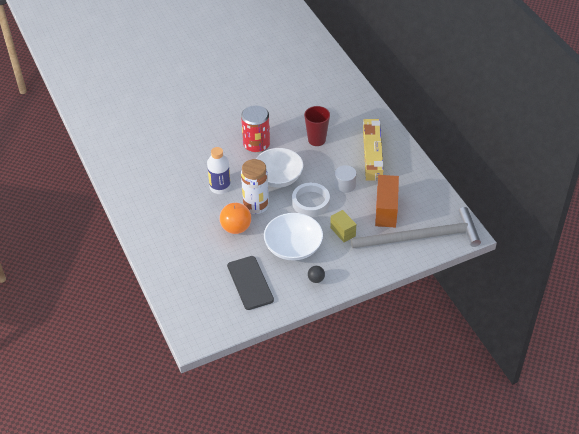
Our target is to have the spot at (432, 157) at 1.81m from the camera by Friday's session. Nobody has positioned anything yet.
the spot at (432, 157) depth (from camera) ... 3.11m
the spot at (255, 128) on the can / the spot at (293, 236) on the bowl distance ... 0.32m
